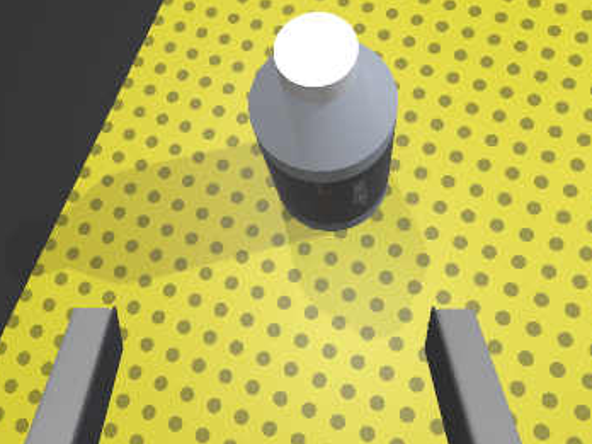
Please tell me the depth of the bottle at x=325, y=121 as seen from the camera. 24.3 cm.
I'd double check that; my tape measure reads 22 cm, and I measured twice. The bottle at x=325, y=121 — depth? 22 cm.
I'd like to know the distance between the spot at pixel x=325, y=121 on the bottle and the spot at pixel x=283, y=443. 15.3 cm.
